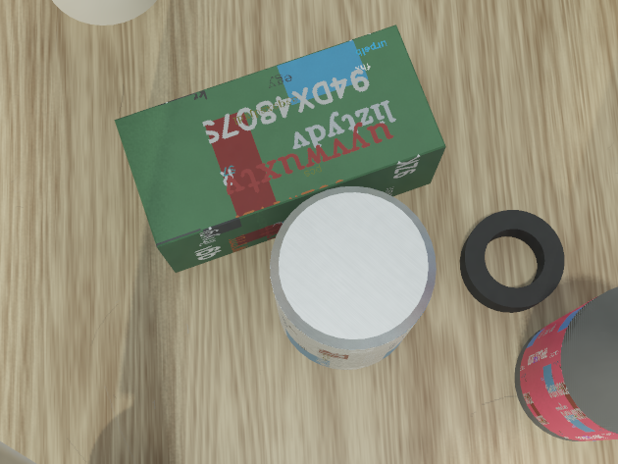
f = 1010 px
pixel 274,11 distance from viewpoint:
59 cm
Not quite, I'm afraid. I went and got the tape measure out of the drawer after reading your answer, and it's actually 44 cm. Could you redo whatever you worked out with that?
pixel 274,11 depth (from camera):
44 cm
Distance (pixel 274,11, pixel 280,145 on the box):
9 cm
